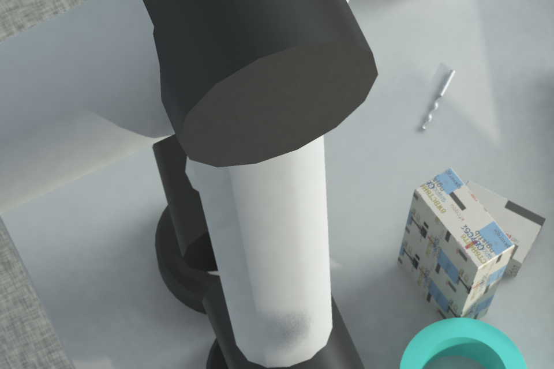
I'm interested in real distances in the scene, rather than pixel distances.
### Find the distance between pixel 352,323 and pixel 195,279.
15 cm

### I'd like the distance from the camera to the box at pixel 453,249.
114.6 cm

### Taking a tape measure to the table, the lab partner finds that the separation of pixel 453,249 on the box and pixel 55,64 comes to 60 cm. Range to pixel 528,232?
137.1 cm

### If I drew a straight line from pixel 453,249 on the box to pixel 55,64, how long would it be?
60 cm

